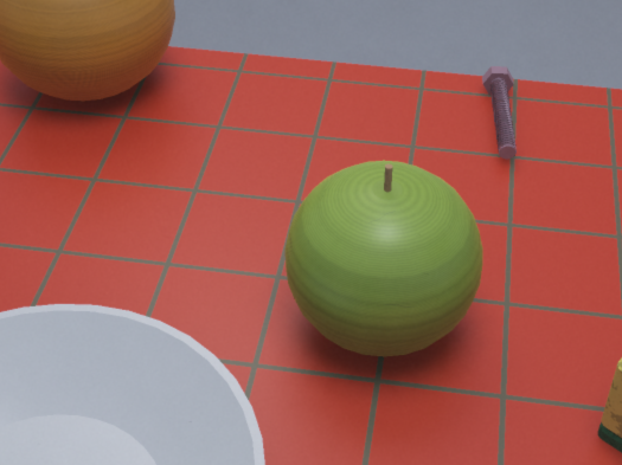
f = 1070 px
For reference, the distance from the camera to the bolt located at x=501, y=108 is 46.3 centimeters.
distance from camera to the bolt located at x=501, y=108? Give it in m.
0.463 metres
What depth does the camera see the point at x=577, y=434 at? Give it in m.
0.351 metres
